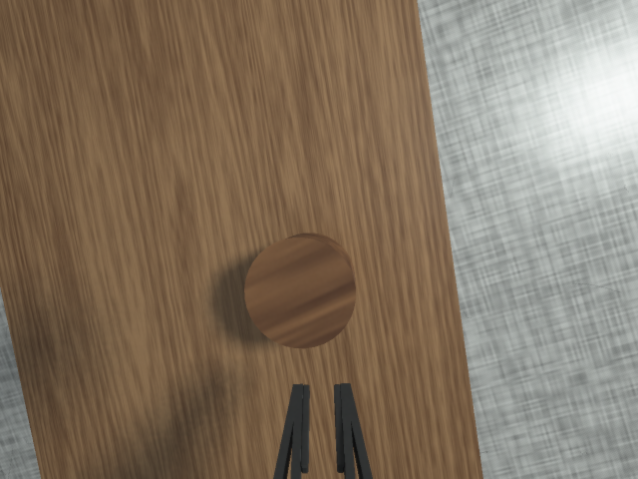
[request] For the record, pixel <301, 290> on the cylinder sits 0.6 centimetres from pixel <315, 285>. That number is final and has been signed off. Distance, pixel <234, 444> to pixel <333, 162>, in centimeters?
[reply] 15.5 centimetres
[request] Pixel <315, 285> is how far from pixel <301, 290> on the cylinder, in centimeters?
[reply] 0.6 centimetres
